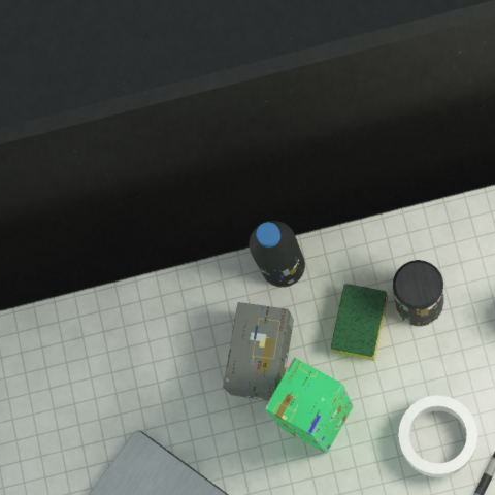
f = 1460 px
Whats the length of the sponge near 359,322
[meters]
0.1
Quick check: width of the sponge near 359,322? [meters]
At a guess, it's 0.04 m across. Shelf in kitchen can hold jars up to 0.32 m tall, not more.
0.06
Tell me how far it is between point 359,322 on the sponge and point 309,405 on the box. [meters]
0.22
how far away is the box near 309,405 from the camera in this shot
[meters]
1.79
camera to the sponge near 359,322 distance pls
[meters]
1.98
